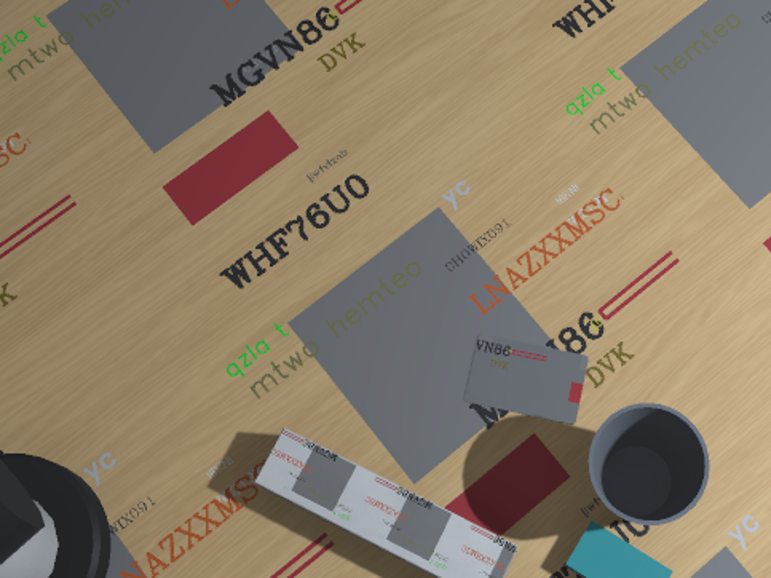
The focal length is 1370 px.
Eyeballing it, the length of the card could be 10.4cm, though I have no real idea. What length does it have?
8.6cm
